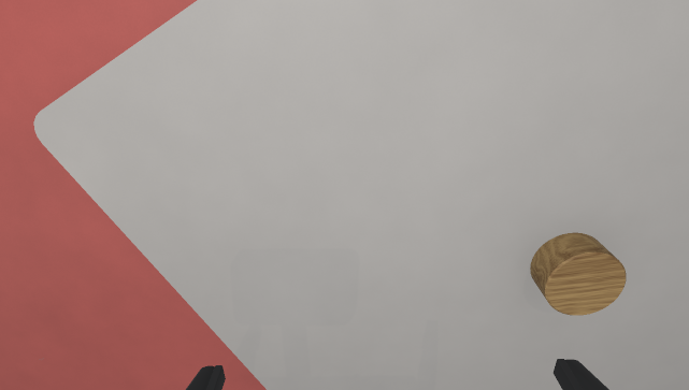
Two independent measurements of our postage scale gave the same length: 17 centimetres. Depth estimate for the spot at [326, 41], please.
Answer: 20.1 centimetres.
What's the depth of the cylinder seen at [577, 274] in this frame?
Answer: 22.7 centimetres.
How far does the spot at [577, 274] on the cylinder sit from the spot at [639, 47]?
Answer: 12.7 centimetres.
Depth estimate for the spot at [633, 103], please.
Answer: 20.9 centimetres.
